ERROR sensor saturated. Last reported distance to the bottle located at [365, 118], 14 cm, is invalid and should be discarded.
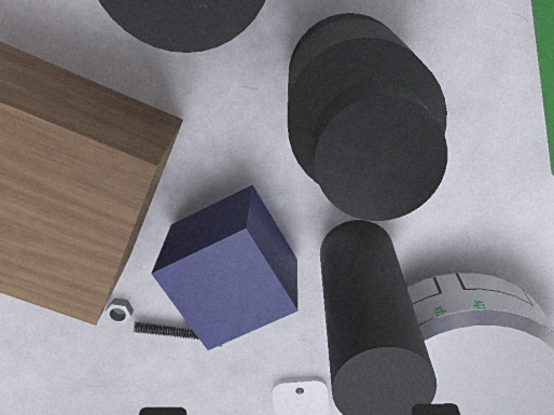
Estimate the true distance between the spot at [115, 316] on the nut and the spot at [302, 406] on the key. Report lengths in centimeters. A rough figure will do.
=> 9 cm.
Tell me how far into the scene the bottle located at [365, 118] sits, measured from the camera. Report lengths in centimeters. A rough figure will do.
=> 13 cm.
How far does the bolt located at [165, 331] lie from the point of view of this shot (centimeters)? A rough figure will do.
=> 25 cm.
